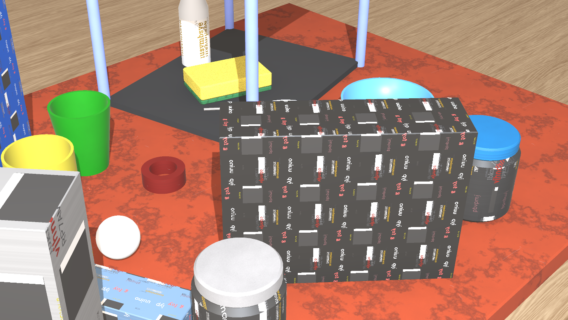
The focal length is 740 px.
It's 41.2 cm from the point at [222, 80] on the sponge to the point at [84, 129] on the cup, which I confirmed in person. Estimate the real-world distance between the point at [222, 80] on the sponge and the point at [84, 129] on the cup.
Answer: 41.2 cm.
